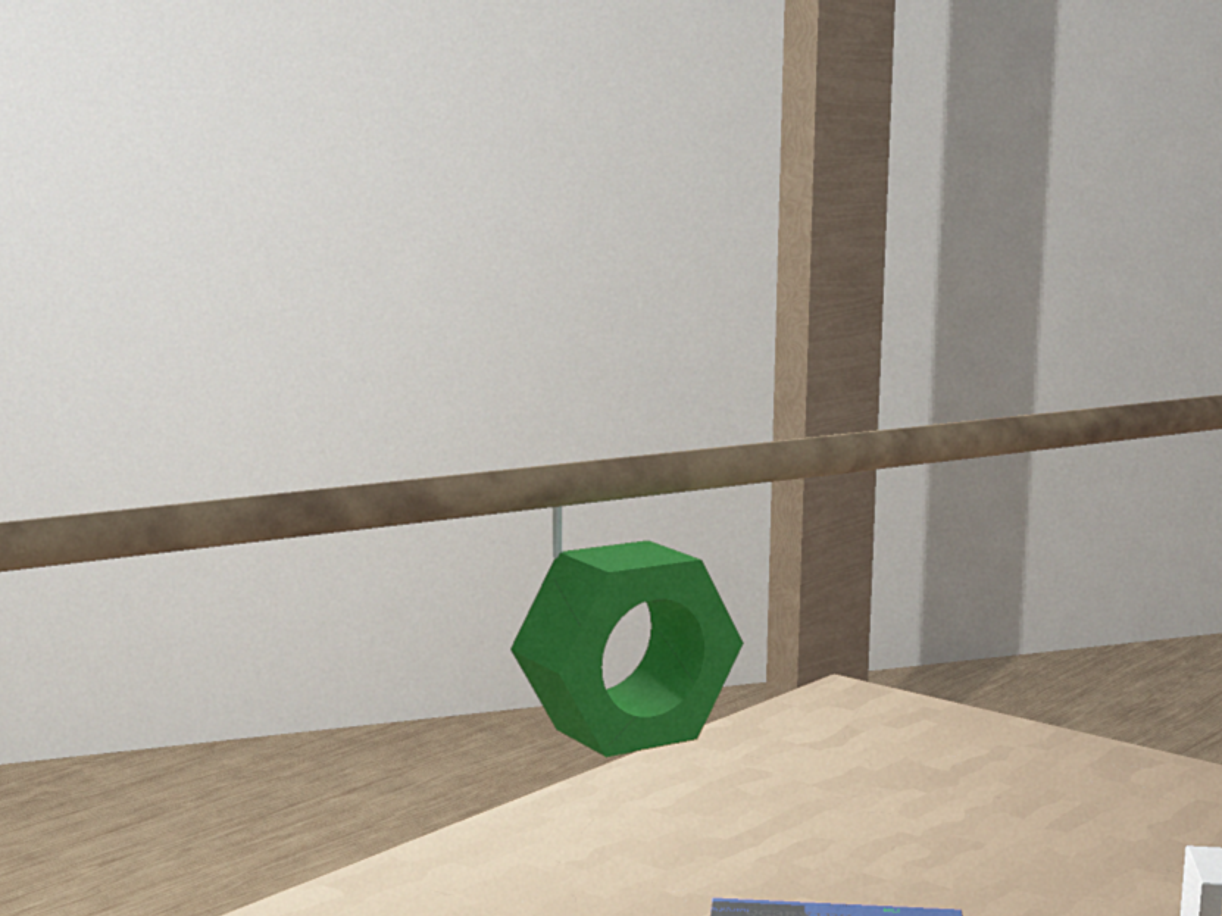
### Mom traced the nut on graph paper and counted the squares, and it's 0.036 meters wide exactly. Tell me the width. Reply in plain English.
That's given as 0.036 meters.

